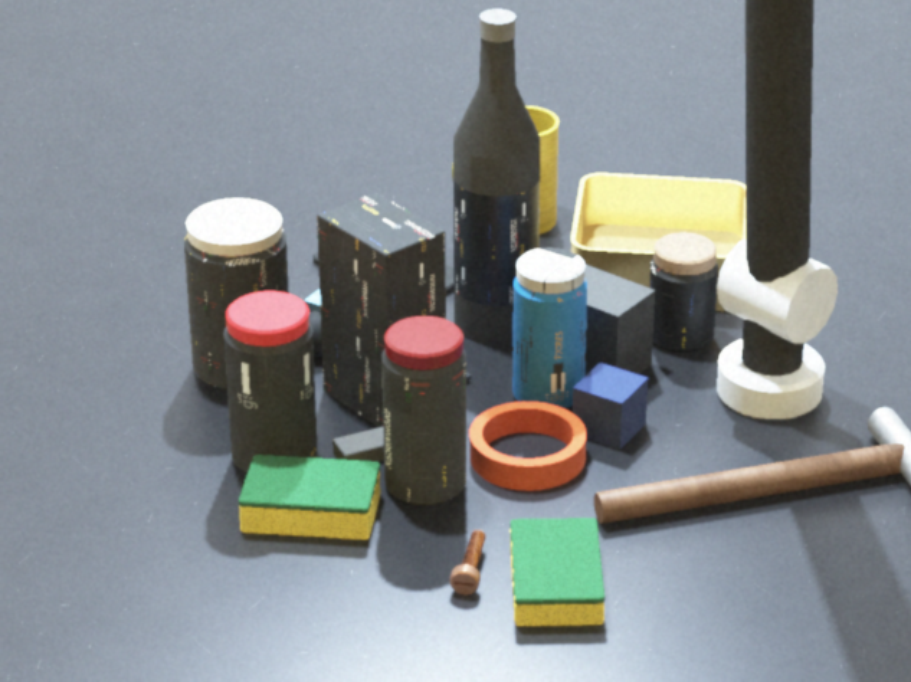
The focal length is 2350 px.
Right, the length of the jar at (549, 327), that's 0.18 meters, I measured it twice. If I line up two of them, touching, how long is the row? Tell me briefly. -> Going by the figure you gave, it's 0.36 meters.
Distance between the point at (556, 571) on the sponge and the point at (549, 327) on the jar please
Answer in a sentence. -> The 3D distance between the point at (556, 571) on the sponge and the point at (549, 327) on the jar comes to 0.36 meters.
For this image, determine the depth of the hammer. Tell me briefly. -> The hammer sits 2.59 meters from the camera.
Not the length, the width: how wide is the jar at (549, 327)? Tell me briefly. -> Edge to edge, the jar at (549, 327) spans 0.08 meters.
